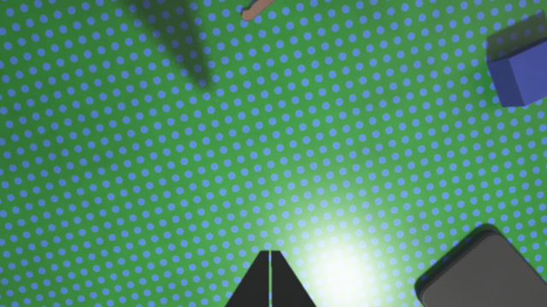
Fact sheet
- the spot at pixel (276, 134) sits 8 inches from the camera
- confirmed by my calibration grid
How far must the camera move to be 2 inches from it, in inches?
6 inches
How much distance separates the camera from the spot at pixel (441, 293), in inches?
8.4 inches
